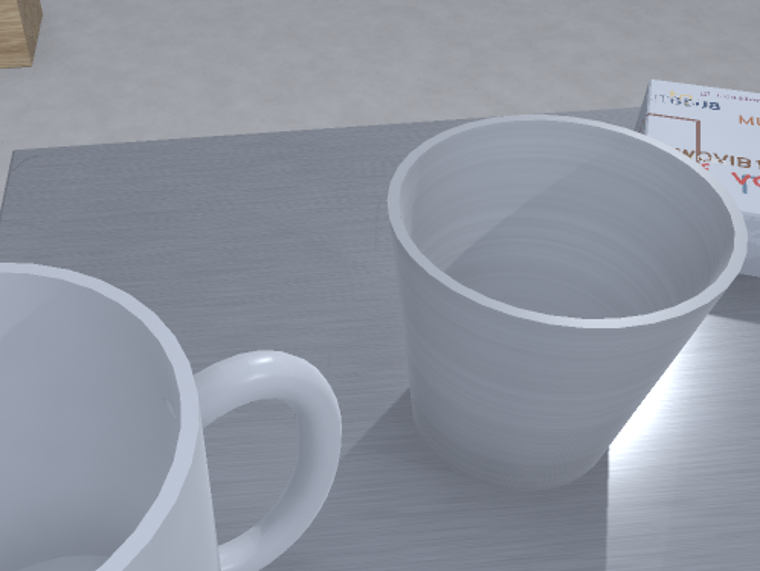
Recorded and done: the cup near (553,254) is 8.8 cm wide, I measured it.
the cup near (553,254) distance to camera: 29 cm
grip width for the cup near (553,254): 8.8 cm
